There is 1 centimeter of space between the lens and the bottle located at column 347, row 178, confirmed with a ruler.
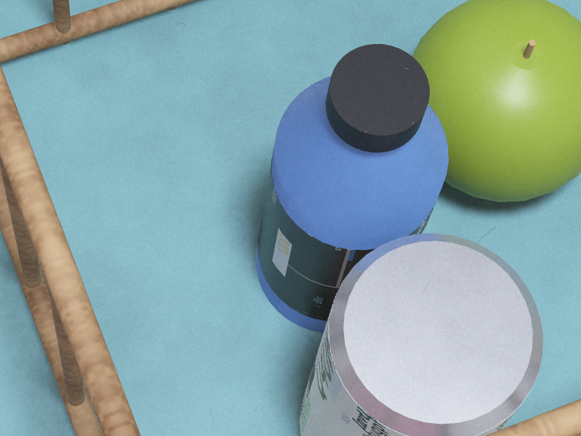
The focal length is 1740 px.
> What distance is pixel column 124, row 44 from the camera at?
About 69.1 centimeters
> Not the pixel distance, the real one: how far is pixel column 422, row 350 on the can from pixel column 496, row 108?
About 12.5 centimeters
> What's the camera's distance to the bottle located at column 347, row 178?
1 centimeter can't be right. It looks like about 53.8 centimeters.
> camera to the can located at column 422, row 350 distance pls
About 52.7 centimeters
